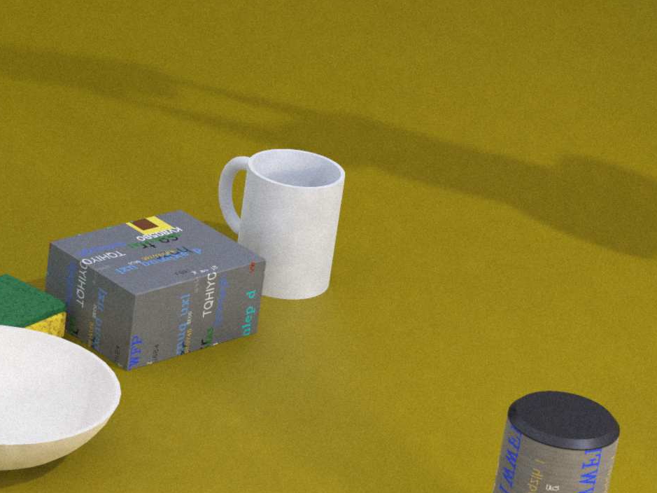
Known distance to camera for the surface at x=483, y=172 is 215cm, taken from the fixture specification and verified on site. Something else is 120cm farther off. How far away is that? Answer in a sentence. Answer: It works out to 335cm.
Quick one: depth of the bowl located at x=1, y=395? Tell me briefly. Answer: 168cm from the camera.
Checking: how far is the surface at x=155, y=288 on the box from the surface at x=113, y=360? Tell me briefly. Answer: 6cm
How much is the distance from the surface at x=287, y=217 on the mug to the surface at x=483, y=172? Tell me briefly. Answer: Straight line: 34cm.
